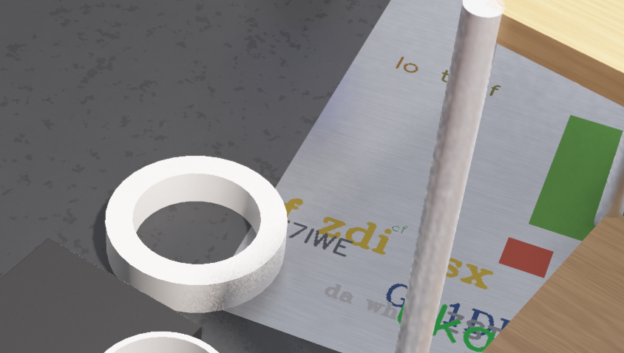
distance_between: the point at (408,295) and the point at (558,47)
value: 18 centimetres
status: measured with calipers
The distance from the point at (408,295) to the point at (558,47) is 18 centimetres.
